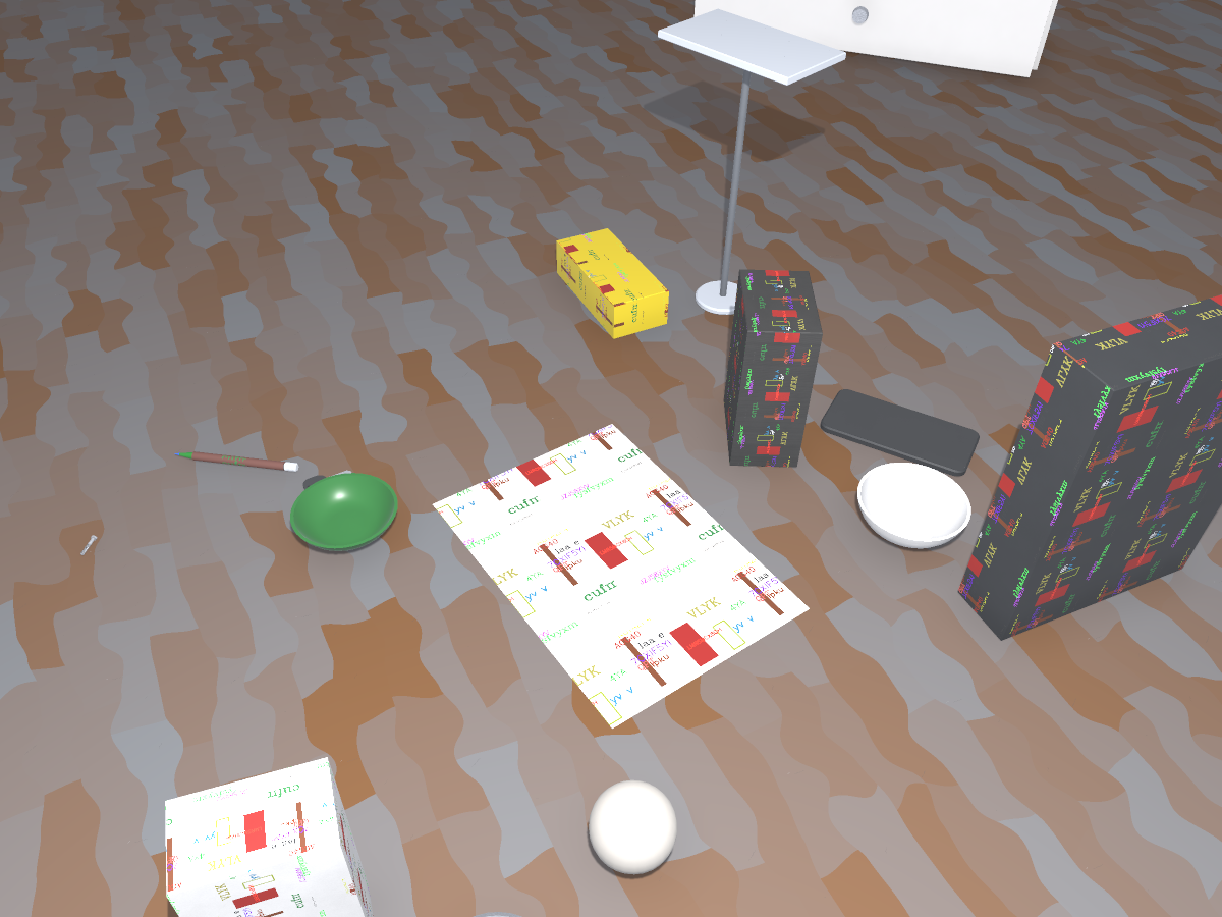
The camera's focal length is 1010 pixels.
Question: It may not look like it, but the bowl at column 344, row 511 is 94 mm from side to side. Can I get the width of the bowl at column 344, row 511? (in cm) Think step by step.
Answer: Physical size ≈ 9.4 cm (as stated)
There's nothing to calculate: the width is 9.4 cm.
